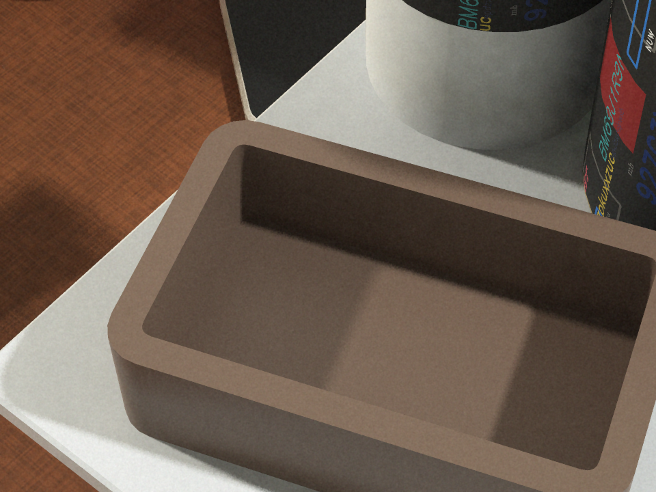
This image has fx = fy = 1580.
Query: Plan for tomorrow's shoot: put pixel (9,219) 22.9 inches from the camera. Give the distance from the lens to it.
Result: Around 23.3 inches.
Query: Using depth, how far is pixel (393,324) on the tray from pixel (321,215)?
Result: roughly 1.2 inches
